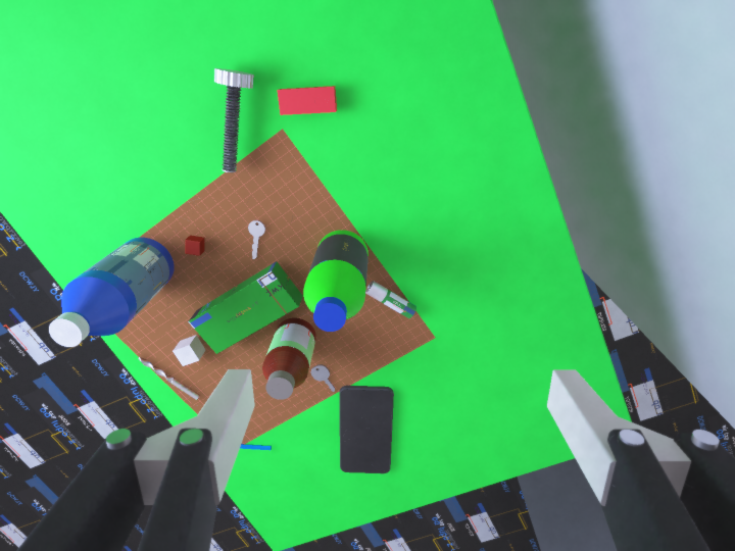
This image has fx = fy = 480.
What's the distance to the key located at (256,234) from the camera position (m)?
The key located at (256,234) sits about 0.577 m away.
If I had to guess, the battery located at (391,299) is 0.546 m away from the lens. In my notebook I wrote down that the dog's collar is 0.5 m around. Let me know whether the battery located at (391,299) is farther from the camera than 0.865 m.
no
